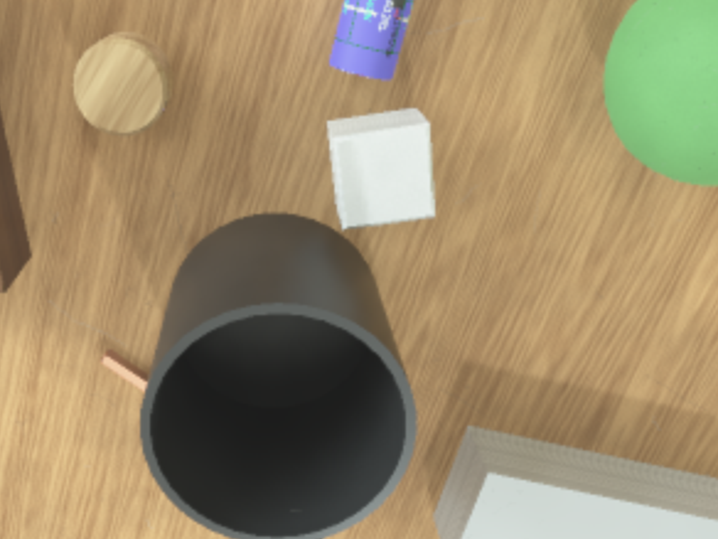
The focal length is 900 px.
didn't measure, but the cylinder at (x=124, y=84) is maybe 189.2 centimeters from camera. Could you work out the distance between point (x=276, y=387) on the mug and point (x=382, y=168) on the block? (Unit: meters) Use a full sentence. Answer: From point (x=276, y=387) on the mug to point (x=382, y=168) on the block it is 0.1 metres.
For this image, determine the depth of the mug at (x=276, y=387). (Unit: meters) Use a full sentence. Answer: The camera sees the mug at (x=276, y=387) at a depth of 0.343 metres.
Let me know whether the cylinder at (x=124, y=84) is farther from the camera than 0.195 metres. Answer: yep
